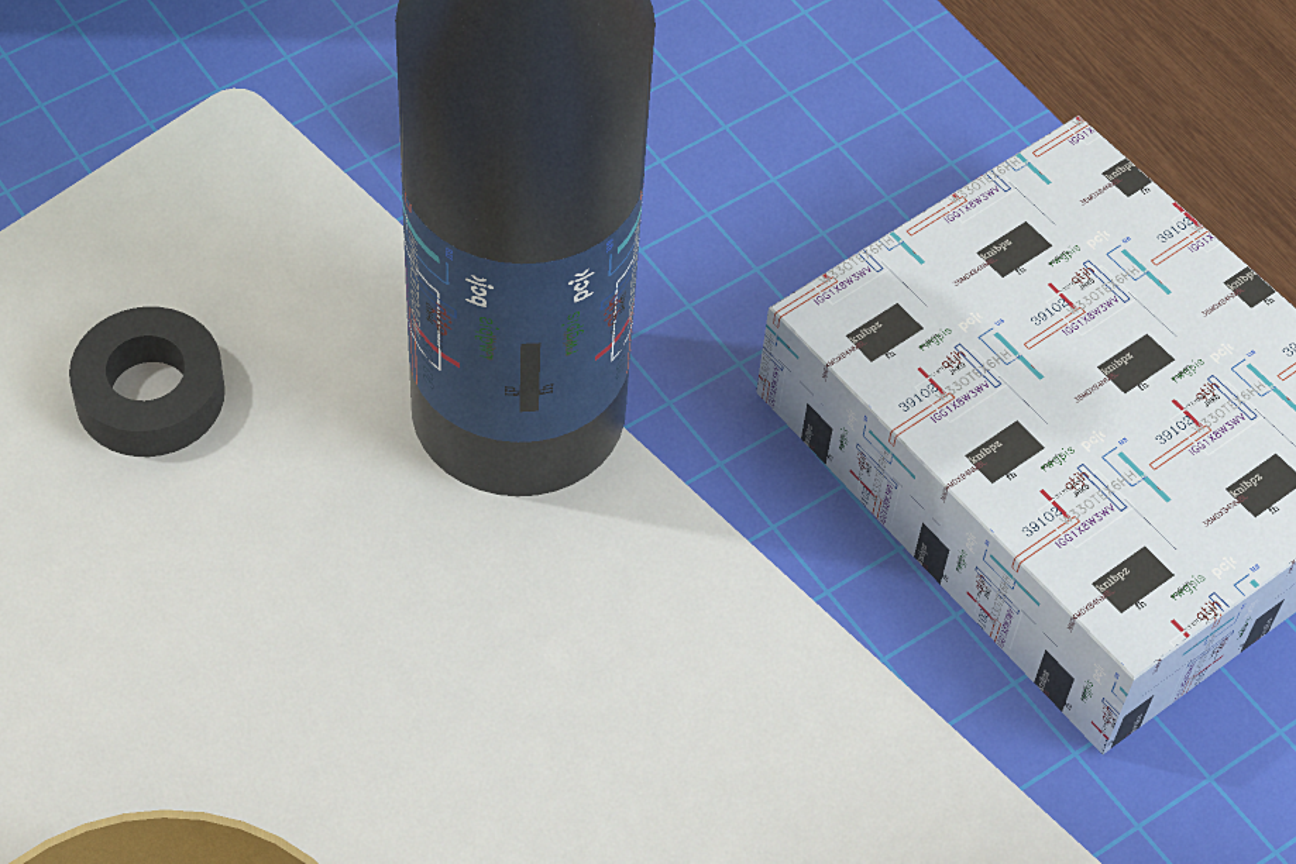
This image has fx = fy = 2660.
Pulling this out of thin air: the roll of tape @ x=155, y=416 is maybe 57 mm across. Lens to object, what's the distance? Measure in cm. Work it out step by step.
Real span ≈ 6.0 cm
Edges: (72, 392), (222, 371)
Apparent span = sqrt((222 - 72)^2 + (392 - 371)^2) = 151 px
Depth = focal length * real span / apparent span = 2660 * 6.0 / 151 = 105.7 cm
